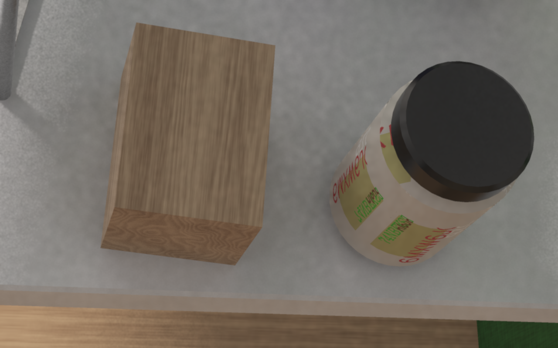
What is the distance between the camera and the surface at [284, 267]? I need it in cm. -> approximately 57 cm
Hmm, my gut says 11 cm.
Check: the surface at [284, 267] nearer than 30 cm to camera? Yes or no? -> no
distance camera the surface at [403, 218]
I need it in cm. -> approximately 52 cm
